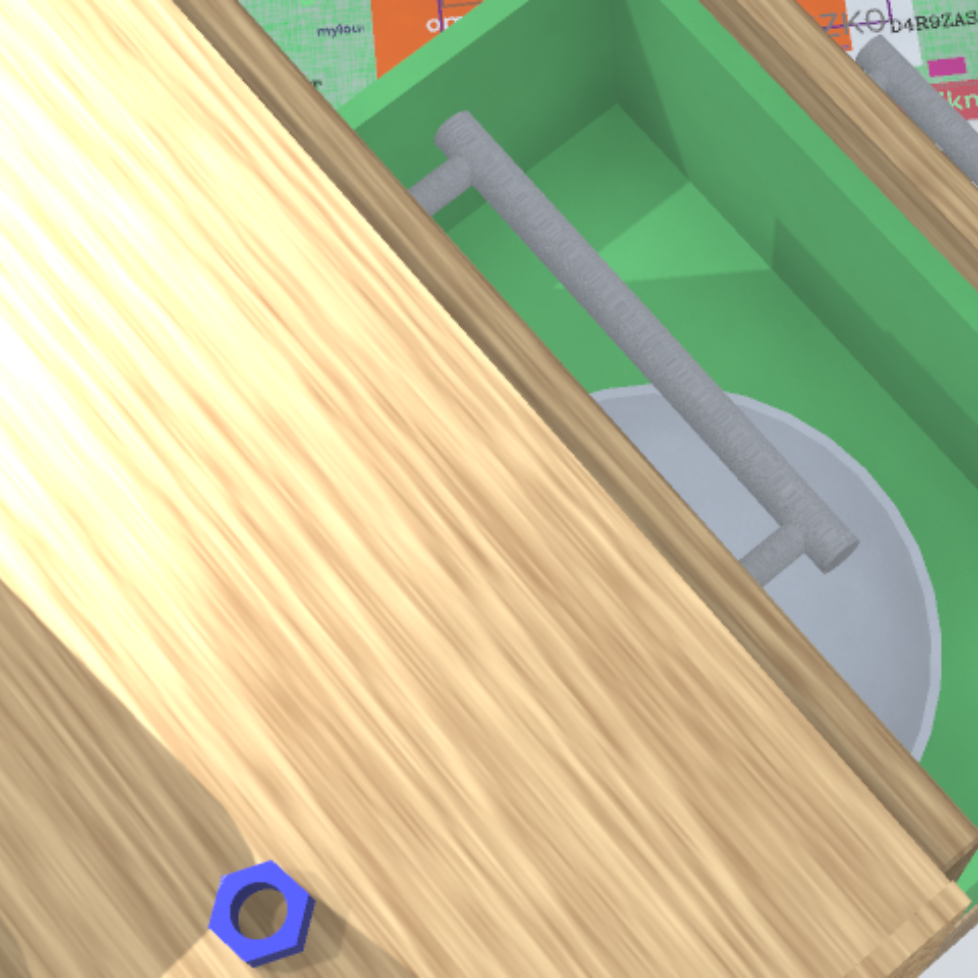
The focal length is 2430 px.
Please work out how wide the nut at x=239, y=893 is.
About 0.02 m
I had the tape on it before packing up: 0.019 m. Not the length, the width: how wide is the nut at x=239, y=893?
0.019 m
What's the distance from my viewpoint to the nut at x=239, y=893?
About 0.423 m
